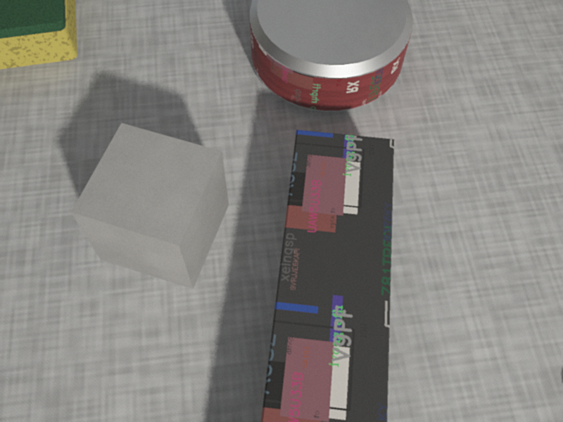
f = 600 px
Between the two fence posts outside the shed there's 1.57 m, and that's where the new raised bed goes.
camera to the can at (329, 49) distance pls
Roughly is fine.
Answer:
0.3 m
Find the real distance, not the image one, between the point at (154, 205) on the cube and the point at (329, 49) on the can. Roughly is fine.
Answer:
0.12 m
